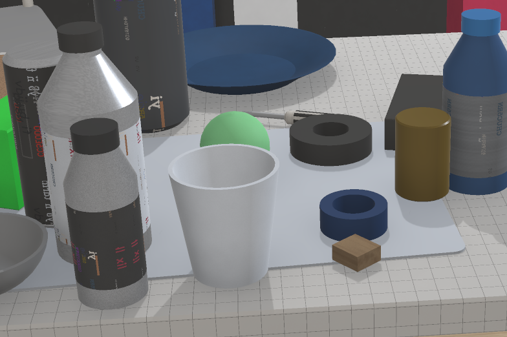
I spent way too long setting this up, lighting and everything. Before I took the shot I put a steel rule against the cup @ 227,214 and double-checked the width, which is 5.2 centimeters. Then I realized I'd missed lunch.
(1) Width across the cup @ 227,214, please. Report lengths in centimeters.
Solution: 5.2 centimeters
